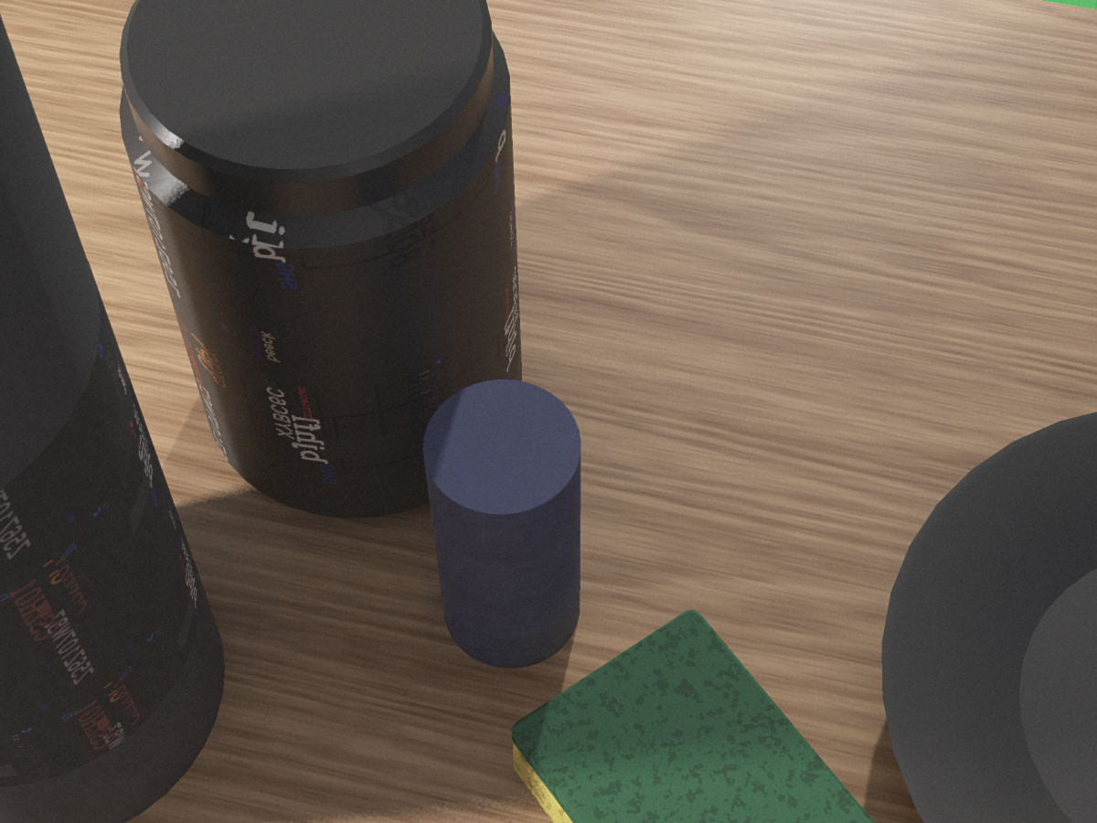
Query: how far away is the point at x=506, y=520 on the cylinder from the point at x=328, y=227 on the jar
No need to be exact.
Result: 0.08 m
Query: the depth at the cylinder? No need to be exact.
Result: 0.43 m
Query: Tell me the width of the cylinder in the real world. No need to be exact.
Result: 0.03 m
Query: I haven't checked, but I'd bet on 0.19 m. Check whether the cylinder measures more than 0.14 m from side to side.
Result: nope
